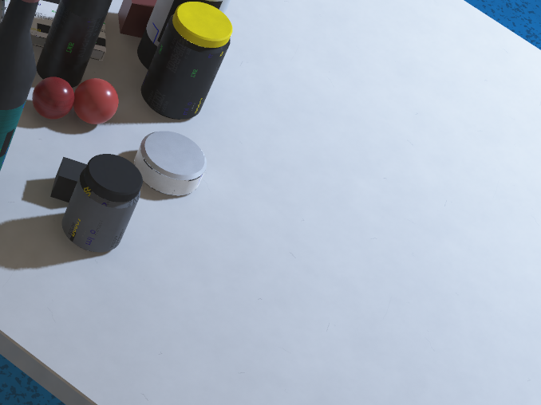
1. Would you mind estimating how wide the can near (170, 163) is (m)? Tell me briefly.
The true width of the can near (170, 163) is 0.08 m.
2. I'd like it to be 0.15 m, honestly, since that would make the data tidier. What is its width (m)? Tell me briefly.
Measured across, the can near (170, 163) comes to 0.08 m.
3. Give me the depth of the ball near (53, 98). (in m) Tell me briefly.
Relative to the camera, the ball near (53, 98) sits at a depth of 2.23 m.
